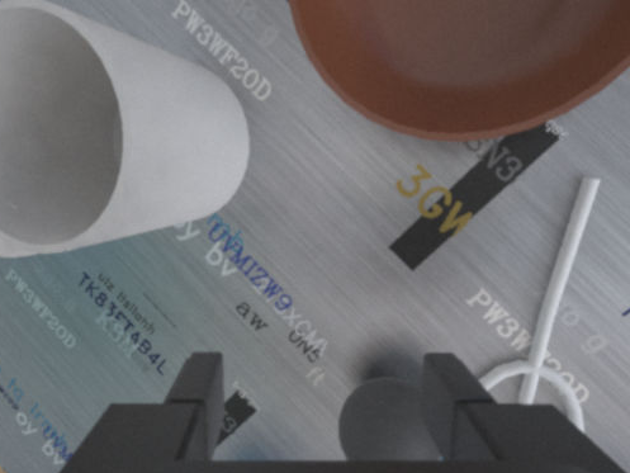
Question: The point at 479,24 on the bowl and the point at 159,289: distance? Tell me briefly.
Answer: About 21.2 centimeters, straight-line.

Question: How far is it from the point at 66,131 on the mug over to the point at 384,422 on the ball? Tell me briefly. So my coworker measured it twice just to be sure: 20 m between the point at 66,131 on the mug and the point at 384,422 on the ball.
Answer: It looks closer to 20.2 centimeters, so I'd double-check that 20 m.

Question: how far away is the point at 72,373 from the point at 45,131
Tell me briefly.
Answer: Close to 17 centimeters.

